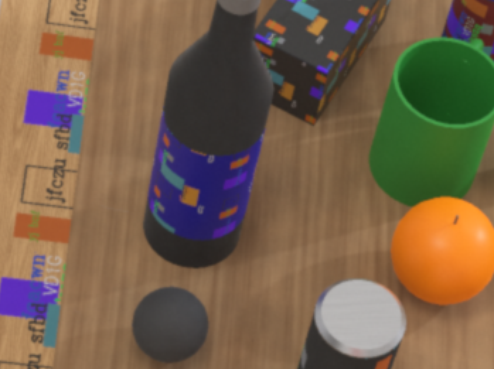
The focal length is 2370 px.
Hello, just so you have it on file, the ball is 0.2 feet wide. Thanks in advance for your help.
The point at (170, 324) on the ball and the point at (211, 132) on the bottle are 0.5 feet apart.
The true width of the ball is 0.2 feet.
